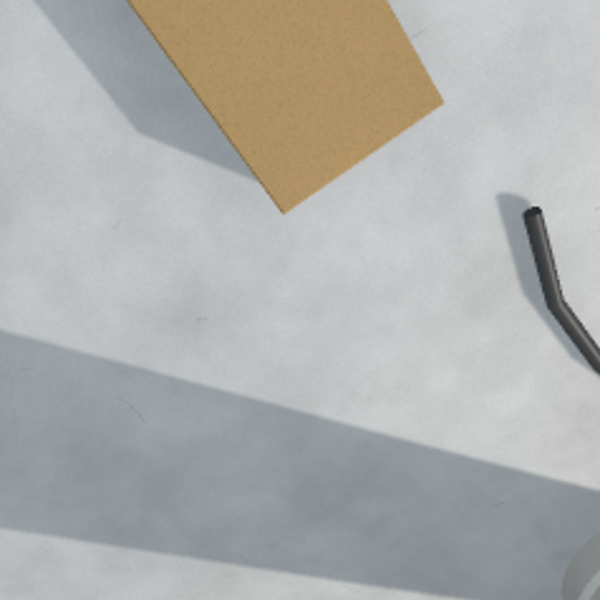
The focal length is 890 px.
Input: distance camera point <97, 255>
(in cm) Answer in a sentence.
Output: The depth is 31.1cm.
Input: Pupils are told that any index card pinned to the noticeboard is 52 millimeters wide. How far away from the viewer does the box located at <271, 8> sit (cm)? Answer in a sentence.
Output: It's 26.1cm away.
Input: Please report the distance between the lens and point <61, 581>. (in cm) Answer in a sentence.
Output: I'd say 38.3cm.
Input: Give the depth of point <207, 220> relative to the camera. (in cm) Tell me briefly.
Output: Roughly 31.1cm.
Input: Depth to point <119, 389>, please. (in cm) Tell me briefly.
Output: Somewhere near 33.9cm.
